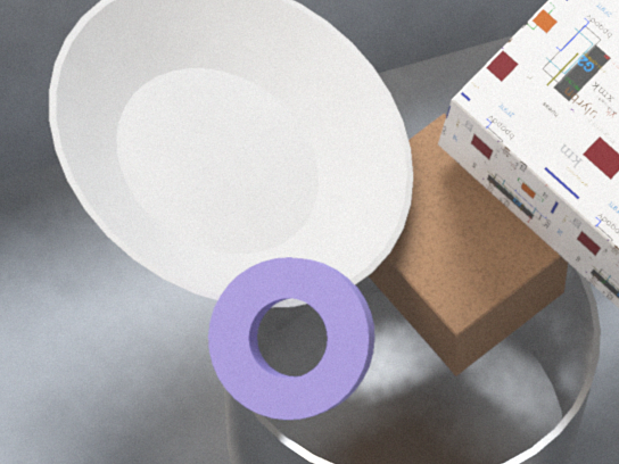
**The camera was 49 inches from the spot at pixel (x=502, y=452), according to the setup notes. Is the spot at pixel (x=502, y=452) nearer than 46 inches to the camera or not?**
no

